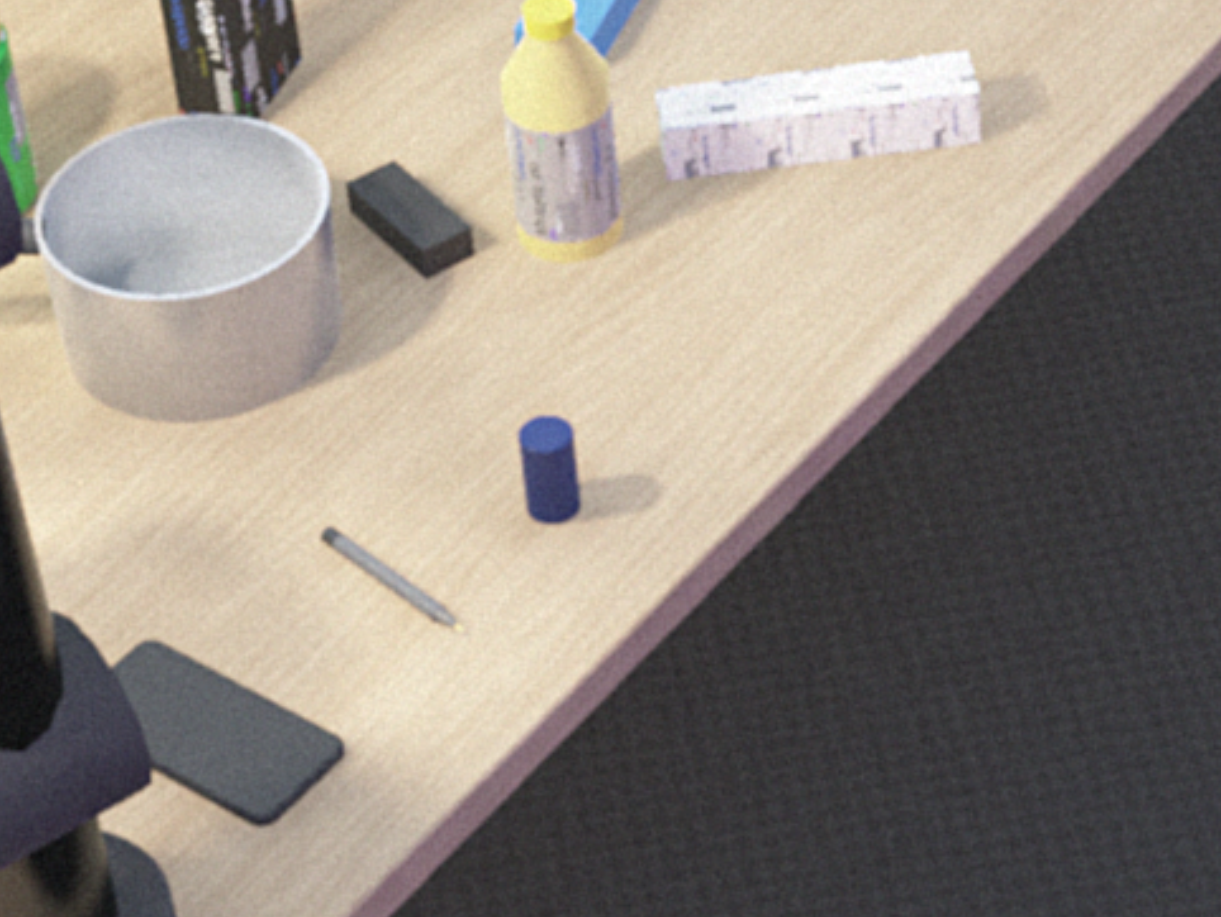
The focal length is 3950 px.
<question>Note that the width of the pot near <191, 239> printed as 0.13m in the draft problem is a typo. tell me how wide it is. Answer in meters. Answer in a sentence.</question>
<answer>In reality, the pot near <191, 239> is 0.16m wide.</answer>
